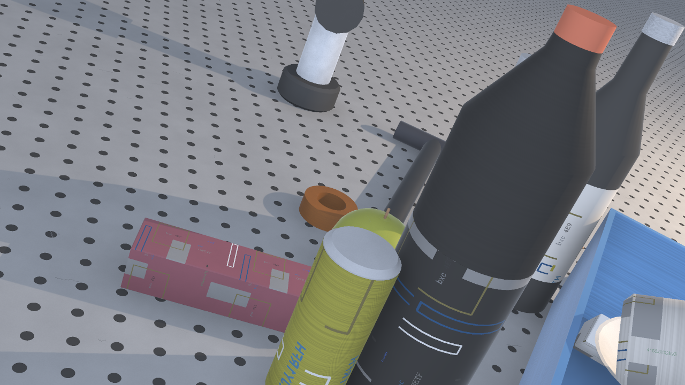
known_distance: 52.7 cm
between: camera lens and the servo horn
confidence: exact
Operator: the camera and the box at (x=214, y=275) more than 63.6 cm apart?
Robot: nope
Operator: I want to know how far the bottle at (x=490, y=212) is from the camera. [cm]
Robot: about 42.7 cm
